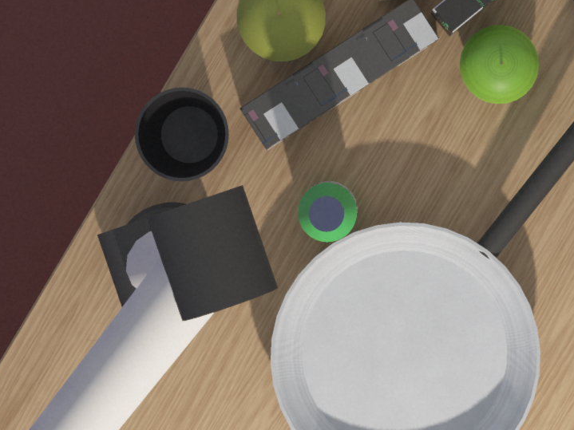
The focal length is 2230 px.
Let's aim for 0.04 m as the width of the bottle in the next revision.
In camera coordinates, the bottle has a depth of 1.87 m.
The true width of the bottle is 0.05 m.
